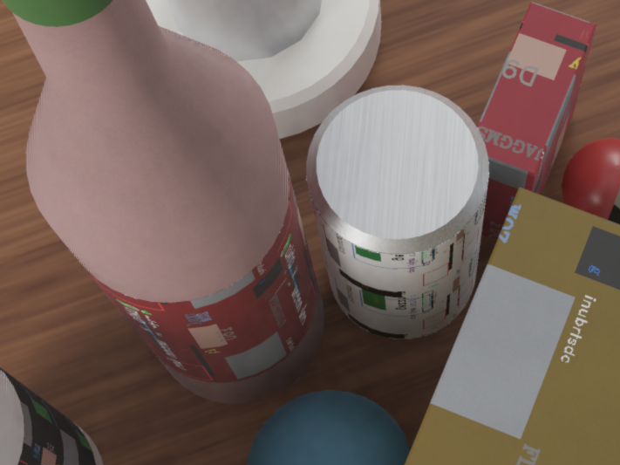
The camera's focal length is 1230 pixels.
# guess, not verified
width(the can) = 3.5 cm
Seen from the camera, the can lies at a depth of 43.4 cm.
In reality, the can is 6.1 cm wide.
